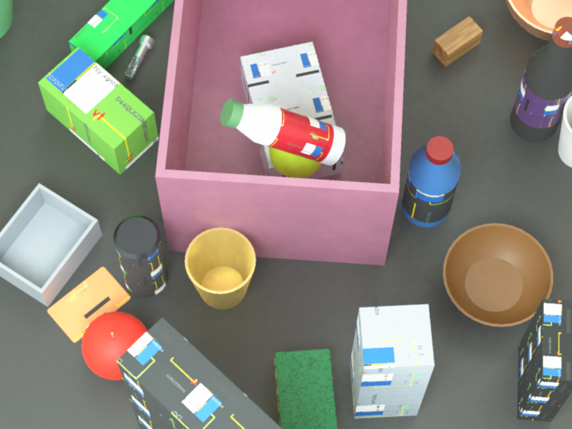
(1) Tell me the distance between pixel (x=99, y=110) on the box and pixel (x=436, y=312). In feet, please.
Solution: 1.5
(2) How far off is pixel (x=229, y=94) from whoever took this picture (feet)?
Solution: 6
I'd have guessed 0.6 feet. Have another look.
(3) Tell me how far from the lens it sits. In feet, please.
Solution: 6
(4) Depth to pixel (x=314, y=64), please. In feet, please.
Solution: 5.8
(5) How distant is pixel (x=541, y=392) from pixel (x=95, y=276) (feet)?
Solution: 1.8
